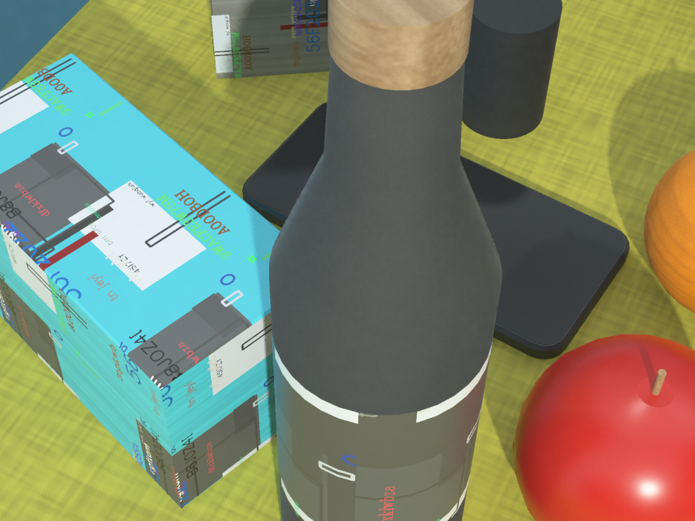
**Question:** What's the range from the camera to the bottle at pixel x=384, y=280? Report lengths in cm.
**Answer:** 30.5

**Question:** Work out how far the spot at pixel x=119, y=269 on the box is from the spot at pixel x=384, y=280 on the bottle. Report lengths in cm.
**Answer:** 13.8

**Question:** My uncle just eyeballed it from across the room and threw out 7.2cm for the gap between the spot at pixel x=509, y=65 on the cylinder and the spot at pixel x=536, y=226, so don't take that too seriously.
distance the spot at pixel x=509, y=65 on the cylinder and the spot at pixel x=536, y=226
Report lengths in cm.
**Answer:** 6.6

